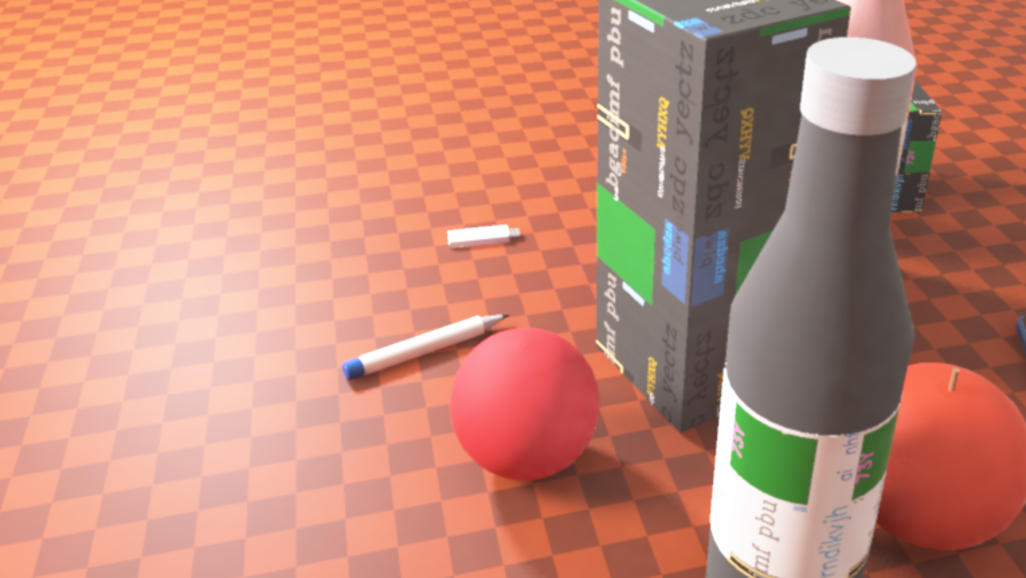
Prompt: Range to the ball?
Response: About 41.8 centimeters

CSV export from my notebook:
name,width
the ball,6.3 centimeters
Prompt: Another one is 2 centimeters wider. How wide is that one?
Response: 8.3 centimeters

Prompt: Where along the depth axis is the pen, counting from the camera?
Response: About 52.1 centimeters

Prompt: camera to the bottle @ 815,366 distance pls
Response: About 30.7 centimeters

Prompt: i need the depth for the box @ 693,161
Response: About 40.6 centimeters

